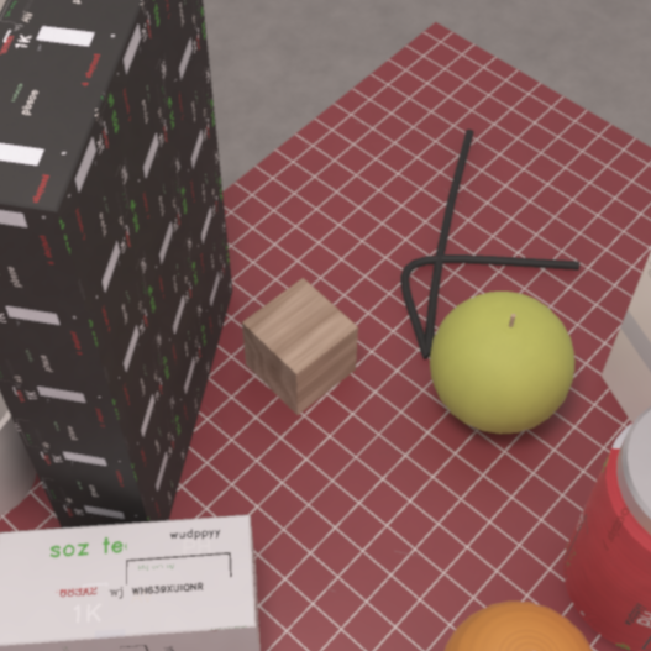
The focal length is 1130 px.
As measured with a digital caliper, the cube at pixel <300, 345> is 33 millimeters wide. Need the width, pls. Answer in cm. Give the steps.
Actual size ≈ 3.3 cm (your figure)
Answer: 3.3 cm
